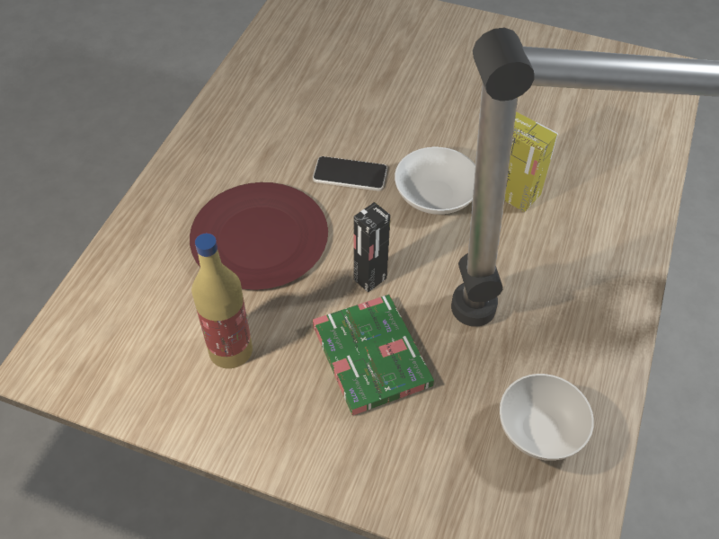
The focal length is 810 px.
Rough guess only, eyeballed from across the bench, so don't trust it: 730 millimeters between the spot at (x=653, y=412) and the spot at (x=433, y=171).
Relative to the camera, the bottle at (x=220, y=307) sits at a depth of 1238 millimeters.
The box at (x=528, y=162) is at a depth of 1501 millimeters.
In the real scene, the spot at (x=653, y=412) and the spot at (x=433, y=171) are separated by 947 millimeters, point to point.
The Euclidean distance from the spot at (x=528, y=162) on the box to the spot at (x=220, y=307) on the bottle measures 640 millimeters.
